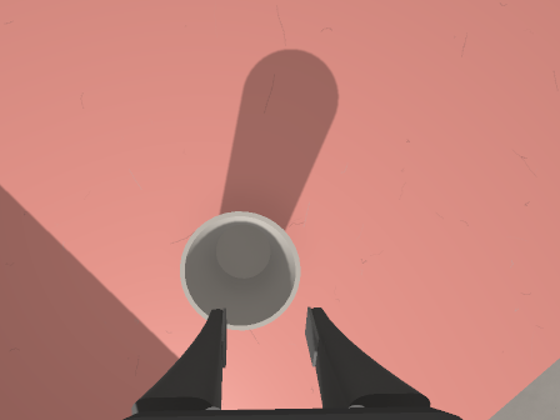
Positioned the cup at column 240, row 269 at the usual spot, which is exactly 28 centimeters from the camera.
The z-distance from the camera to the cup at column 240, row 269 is 28 centimeters.
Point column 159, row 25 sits 27 centimeters from the camera.
